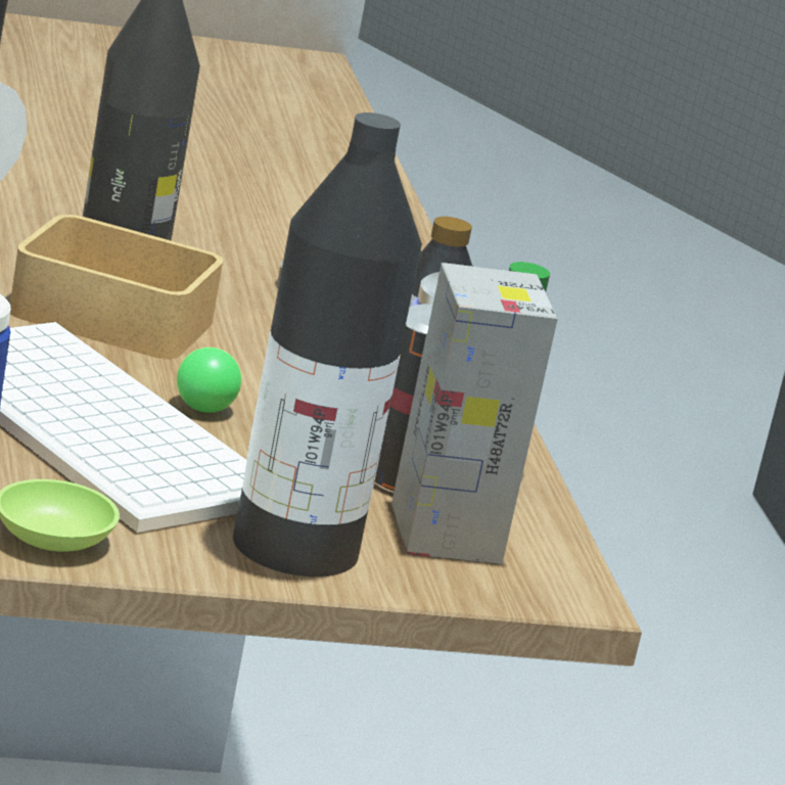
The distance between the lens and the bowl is 1.93 metres.
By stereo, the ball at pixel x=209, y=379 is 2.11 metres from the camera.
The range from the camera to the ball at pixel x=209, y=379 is 2.11 metres.
